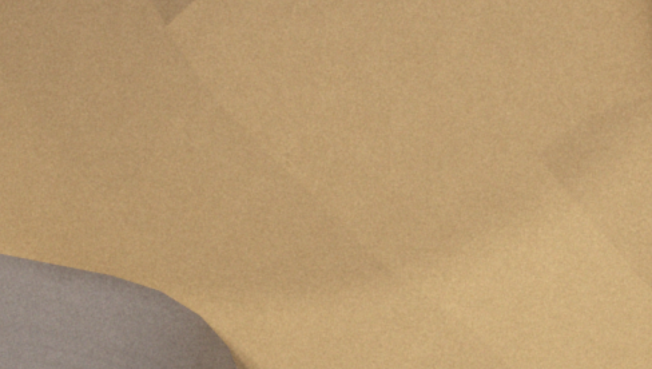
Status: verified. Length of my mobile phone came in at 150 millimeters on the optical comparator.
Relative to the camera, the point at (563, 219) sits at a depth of 131 millimeters.
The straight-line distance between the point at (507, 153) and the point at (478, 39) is 16 millimeters.
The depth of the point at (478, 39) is 117 millimeters.
